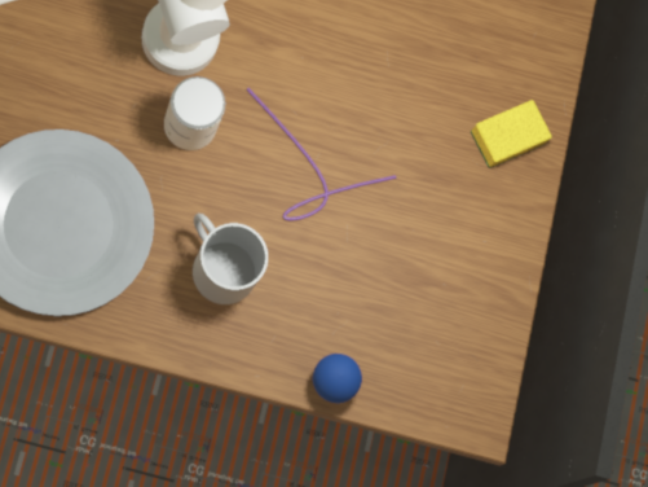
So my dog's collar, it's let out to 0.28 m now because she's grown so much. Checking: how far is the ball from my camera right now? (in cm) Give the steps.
Physical size ≈ 6.4 cm
Edge pixels: (313, 378), (361, 378)
Size in pixels = 361 - 313 = 48 px
Focal length ≈ 1710 px
Distance = focal length × physical size / size in pixels = 1710 × 6.4 / 48 = 228.0 cm
